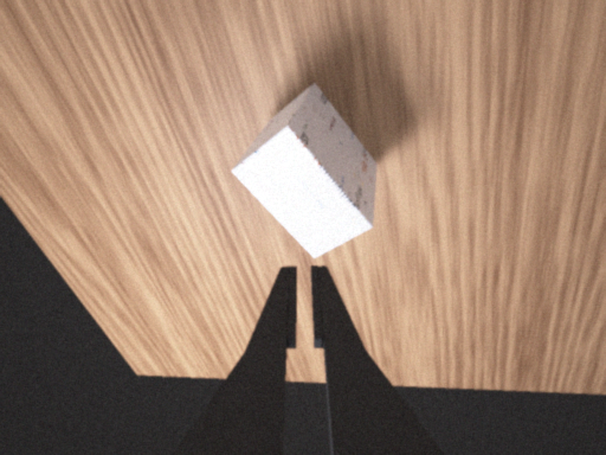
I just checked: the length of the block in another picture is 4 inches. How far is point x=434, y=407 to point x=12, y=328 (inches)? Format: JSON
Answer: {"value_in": 93.8}
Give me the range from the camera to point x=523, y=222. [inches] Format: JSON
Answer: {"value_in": 11}
